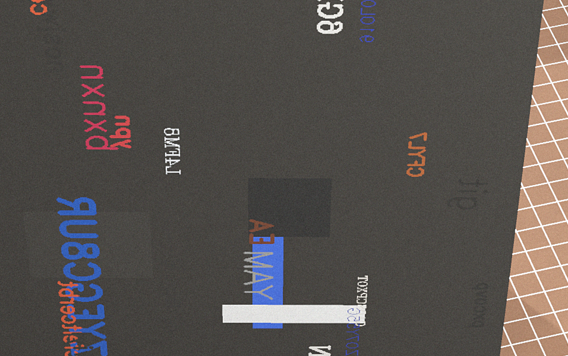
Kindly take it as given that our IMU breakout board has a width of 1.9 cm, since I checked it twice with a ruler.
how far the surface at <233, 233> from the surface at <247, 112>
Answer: approximately 5.9 cm
